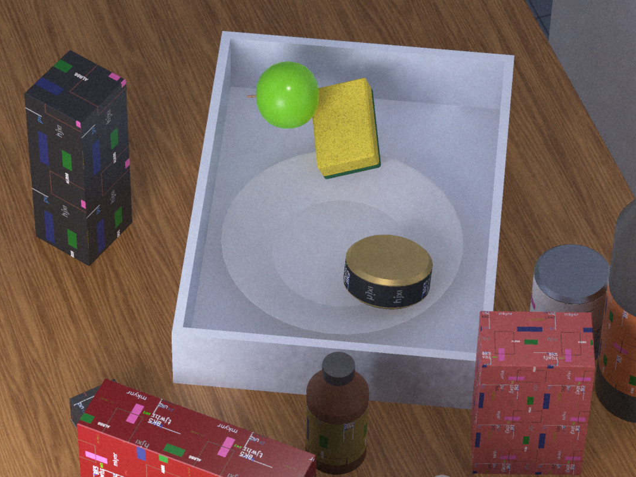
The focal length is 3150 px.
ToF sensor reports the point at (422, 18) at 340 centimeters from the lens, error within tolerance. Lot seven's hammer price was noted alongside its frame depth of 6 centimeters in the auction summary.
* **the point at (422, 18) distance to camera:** 340 centimeters
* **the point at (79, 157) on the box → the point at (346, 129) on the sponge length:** 31 centimeters
